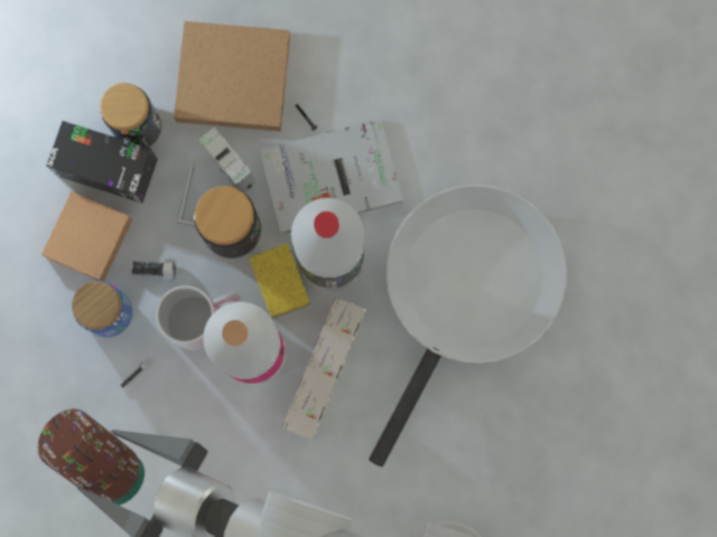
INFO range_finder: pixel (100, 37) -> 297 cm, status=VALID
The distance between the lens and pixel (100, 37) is 297 cm.
